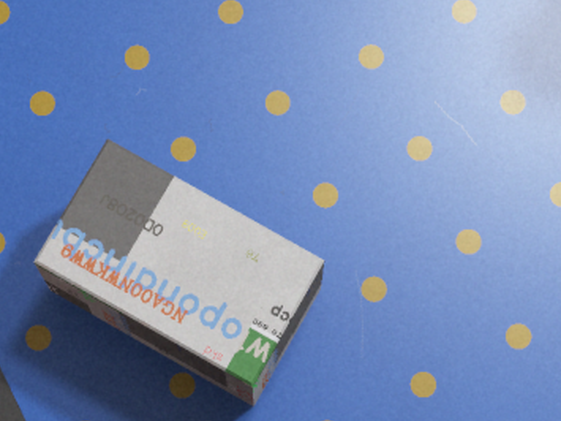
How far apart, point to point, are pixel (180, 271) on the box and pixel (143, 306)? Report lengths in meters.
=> 0.014 meters
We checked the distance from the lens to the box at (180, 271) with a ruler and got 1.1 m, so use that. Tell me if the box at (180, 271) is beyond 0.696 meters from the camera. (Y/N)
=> Y
